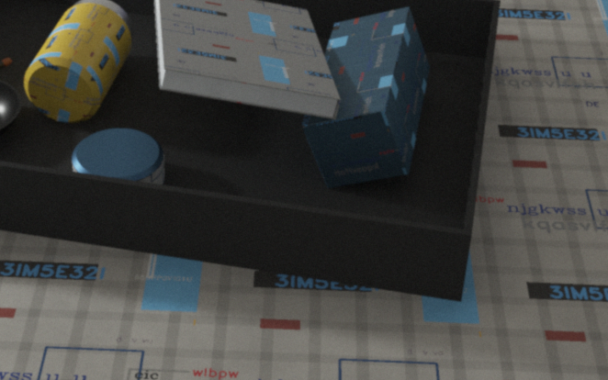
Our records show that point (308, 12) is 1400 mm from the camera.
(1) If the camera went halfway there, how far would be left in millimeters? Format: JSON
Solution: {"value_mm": 700}
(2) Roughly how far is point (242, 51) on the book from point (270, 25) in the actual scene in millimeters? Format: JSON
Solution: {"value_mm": 97}
